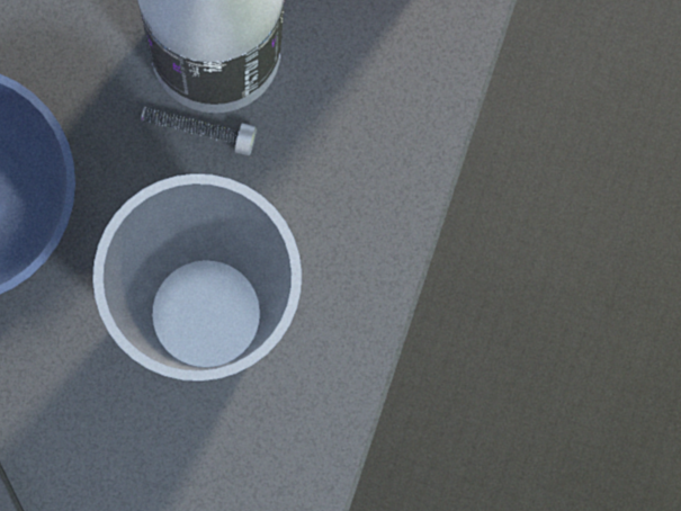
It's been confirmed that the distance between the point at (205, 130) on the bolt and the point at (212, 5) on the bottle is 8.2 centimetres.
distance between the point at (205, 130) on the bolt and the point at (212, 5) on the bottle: 8.2 centimetres
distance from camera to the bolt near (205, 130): 51.7 centimetres
